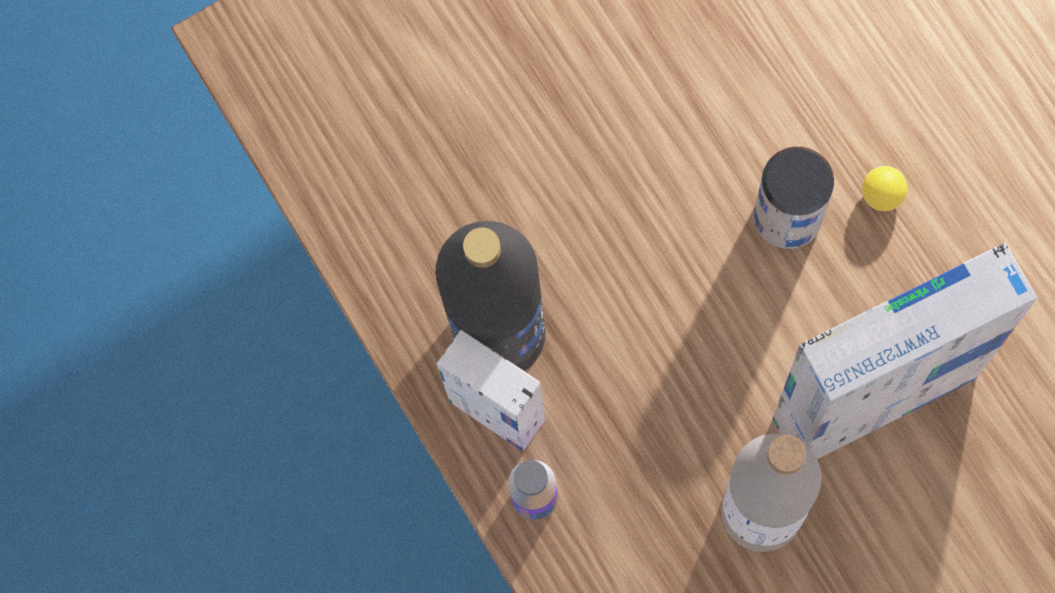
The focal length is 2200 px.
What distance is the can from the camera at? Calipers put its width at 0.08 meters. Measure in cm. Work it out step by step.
True span = 8.0 cm (your figure)
Edge pixels: (759, 186), (826, 208)
Apparent span = sqrt((826 - 759)^2 + (208 - 186)^2) = 71 px
Depth = focal length * true span / apparent span = 2200 * 8.0 / 71 = 247.9 cm
